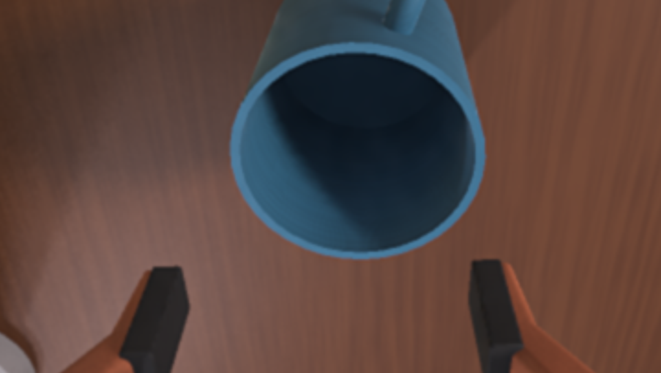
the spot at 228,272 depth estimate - 37 cm.
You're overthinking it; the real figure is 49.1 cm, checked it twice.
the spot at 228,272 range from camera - 49.1 cm.
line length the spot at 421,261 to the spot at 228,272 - 14 cm.
